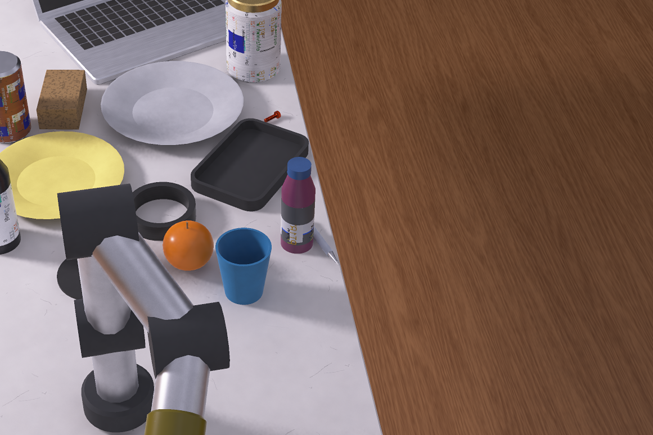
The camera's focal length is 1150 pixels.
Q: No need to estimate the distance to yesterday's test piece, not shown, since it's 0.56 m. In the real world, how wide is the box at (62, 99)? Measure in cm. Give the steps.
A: Distance from the camera ≈ 169.9 cm
Endpoints: (39, 99), (84, 99)
Apparent span = 84 - 39 = 45 px
Real span = distance from the camera × apparent span / focal length = 169.9 × 45 / 1150 = 6.6 cm
